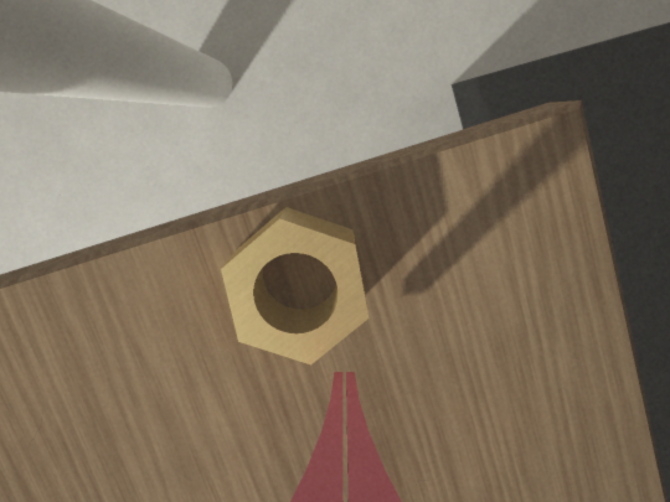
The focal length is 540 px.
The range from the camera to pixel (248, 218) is 17cm.
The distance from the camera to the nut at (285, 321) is 16.5cm.
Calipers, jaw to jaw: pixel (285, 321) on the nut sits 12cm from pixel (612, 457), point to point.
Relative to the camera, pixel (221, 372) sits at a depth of 17.6cm.
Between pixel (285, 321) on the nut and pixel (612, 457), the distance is 12cm.
